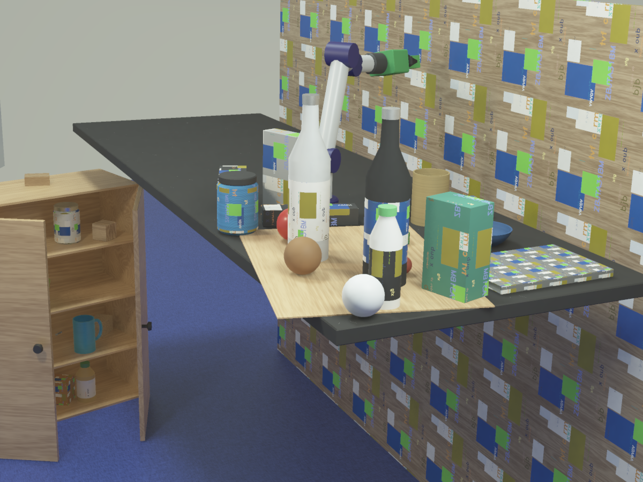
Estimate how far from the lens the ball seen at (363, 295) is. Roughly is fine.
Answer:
The ball seen at (363, 295) is at a depth of 1.5 metres.
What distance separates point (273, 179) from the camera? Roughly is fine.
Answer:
The distance between the lens and point (273, 179) is 2.2 metres.
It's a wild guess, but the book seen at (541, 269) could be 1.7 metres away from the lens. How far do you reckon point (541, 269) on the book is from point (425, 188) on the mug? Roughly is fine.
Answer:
Point (541, 269) on the book and point (425, 188) on the mug are 0.4 metres apart.
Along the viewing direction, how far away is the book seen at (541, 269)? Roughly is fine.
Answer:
The book seen at (541, 269) is at a depth of 1.8 metres.
